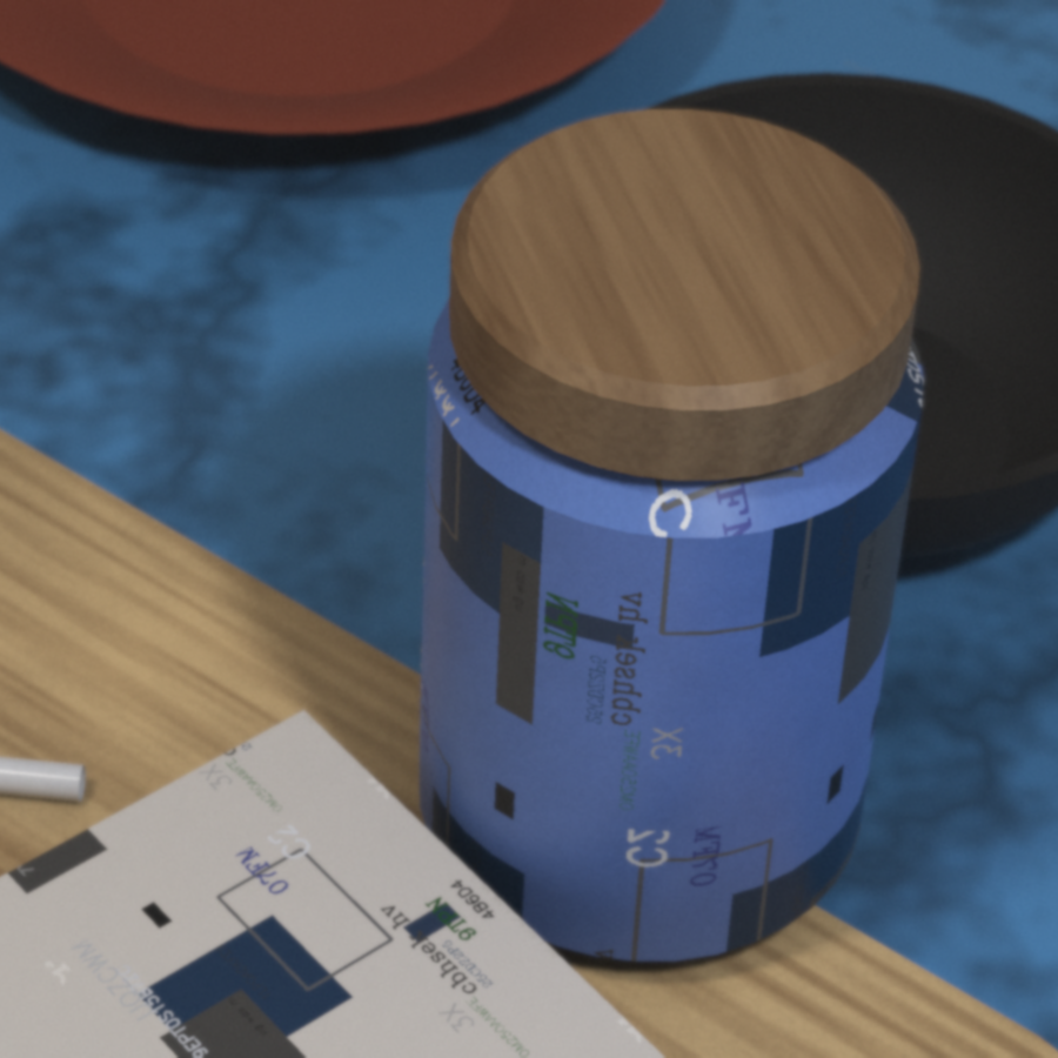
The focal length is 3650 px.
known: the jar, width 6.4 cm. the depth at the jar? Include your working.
Real size ≈ 6.4 cm (your figure)
Endpoints: (425, 530), (902, 540)
Size in the image = √((902 - 425)² + (540 - 530)²) = 477 px
Distance from the camera = focal length × real size / size in the image = 3650 × 6.4 / 477 = 49.0 cm
